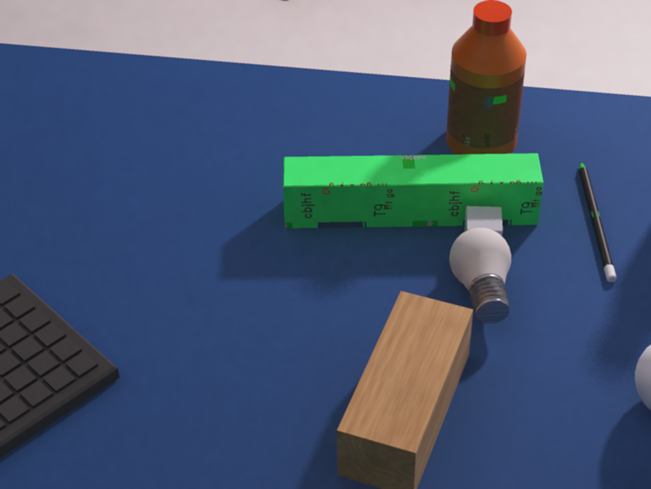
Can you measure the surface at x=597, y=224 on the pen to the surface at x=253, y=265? 26.8 centimetres.
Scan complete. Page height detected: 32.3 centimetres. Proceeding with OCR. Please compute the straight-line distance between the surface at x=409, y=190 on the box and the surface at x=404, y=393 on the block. 20.7 centimetres.
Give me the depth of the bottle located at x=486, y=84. 102.9 centimetres.
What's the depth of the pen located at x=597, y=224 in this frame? 101.9 centimetres.
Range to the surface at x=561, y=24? 228.9 centimetres.
